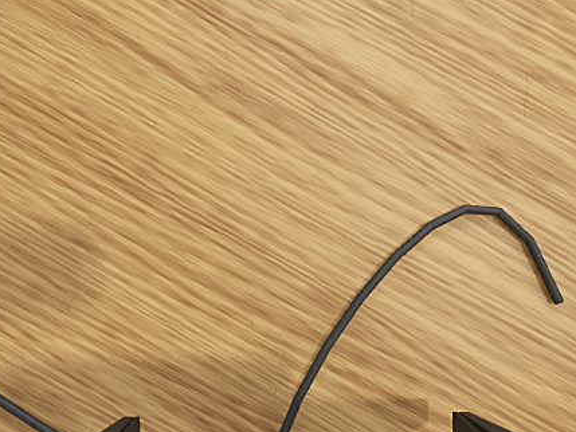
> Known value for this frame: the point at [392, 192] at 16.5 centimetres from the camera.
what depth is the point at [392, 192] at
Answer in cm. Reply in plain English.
The camera is separated from the point at [392, 192] by 16.5 centimeters.
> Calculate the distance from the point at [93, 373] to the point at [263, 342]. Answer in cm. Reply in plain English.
The distance from the point at [93, 373] to the point at [263, 342] is 6.4 centimeters.
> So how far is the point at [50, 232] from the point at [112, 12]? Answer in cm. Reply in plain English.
The segment joining the point at [50, 232] and the point at [112, 12] has a length of 8.6 centimeters.
